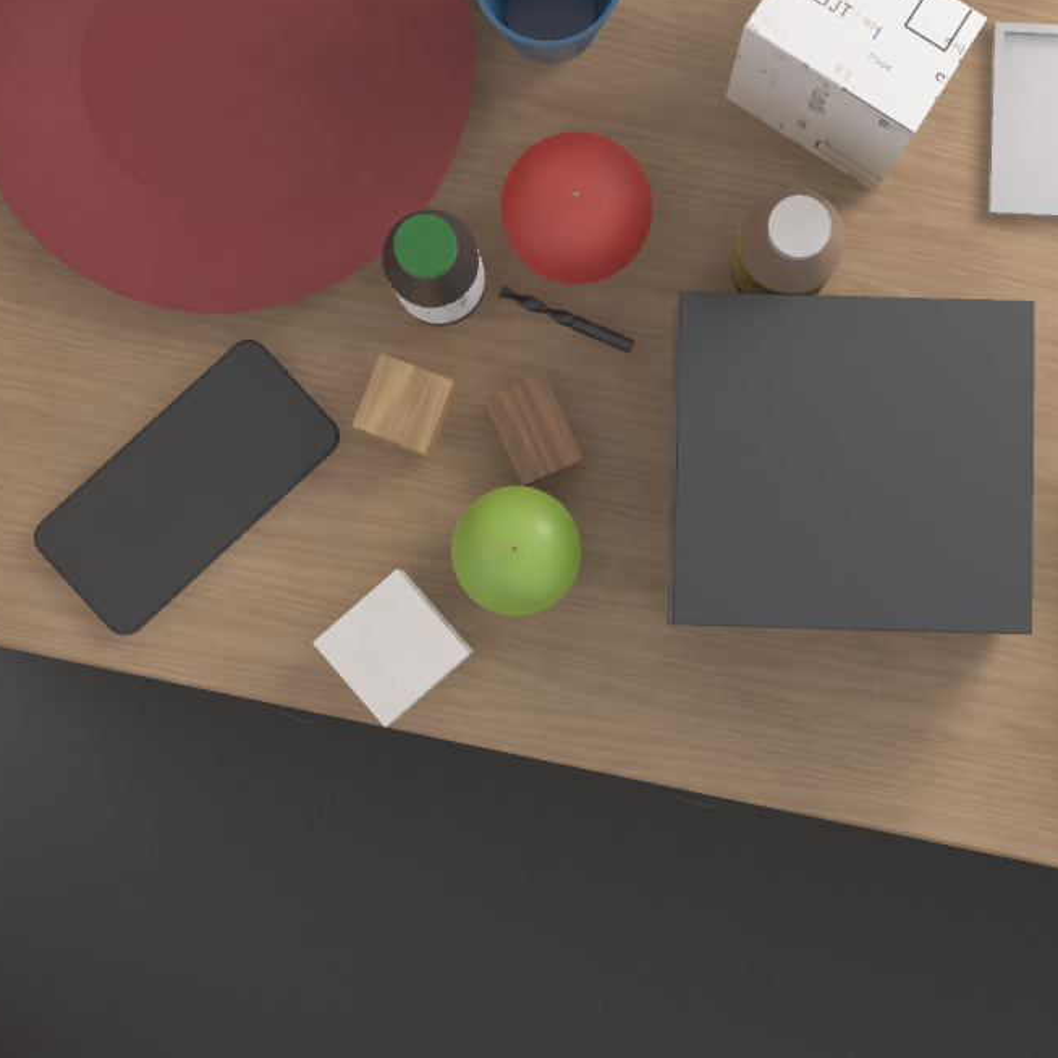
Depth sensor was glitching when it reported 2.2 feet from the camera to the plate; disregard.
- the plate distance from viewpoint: 4.6 feet
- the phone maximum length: 0.5 feet
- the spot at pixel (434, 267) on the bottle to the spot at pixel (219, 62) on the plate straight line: 0.7 feet
